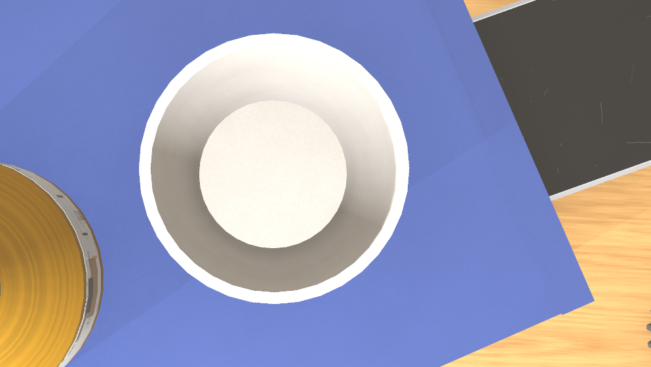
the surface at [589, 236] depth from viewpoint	122.8 centimeters
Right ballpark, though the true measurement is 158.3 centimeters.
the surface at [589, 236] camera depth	158.3 centimeters
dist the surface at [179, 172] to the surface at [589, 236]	48.2 centimeters
